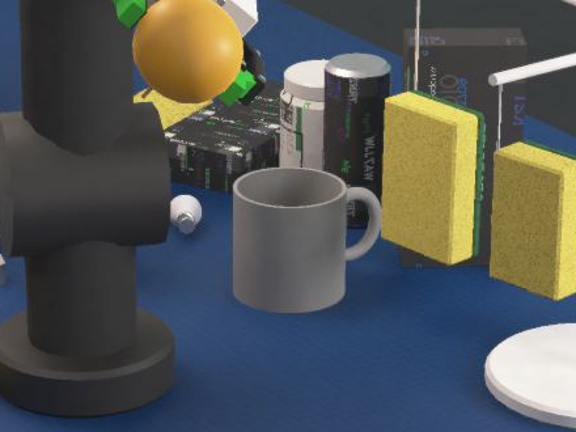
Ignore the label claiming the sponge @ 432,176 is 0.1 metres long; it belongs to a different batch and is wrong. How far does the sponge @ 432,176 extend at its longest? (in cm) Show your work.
Depth ≈ 192.7 cm
Edge pixels: (428, 256), (435, 98)
Span in the image = sqrt((435 - 428)^2 + (256 - 98)^2) = 158 px
Focal length ≈ 2680 px
Real span = depth * span in the image / focal length = 192.7 * 158 / 2680 = 11.4 cm
